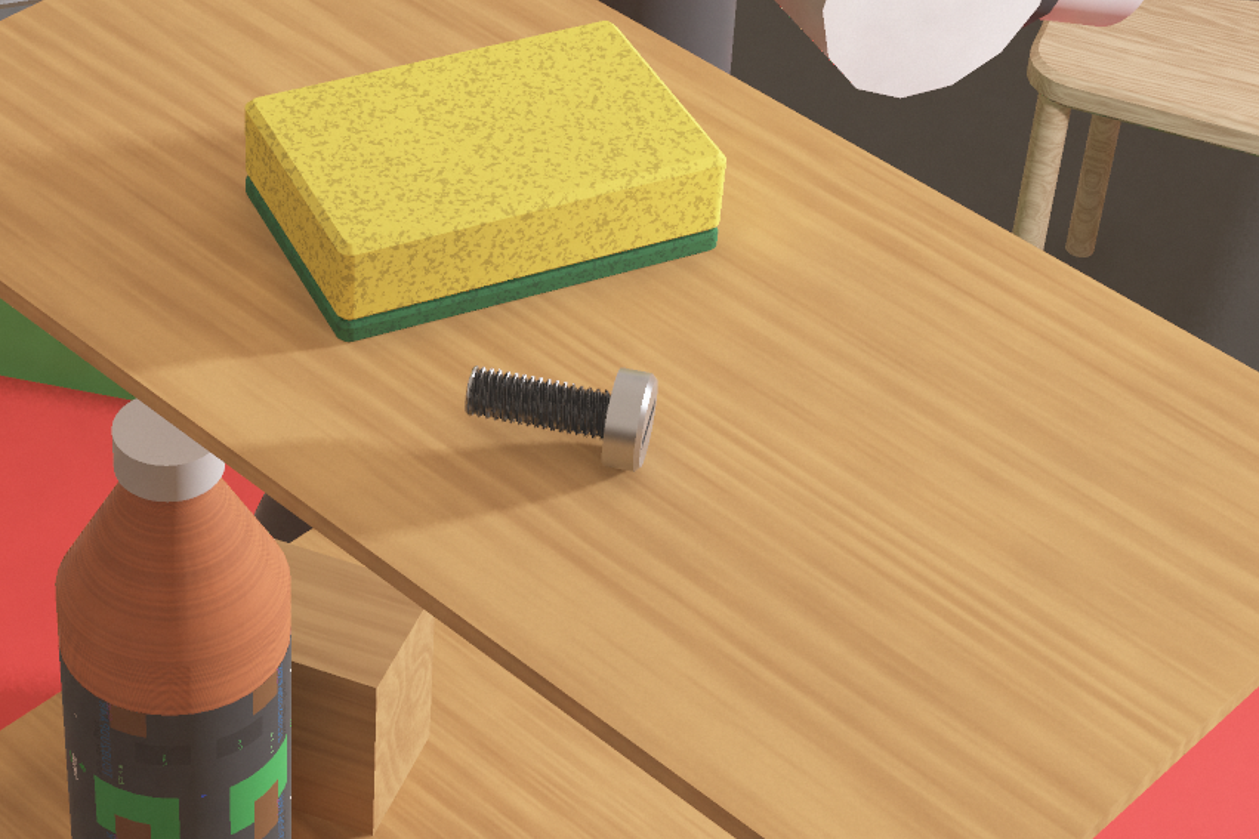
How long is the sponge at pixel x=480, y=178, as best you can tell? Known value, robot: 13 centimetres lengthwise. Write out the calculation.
True span ≈ 13.0 cm (as stated)
There's nothing to calculate: the length is 13.0 cm.
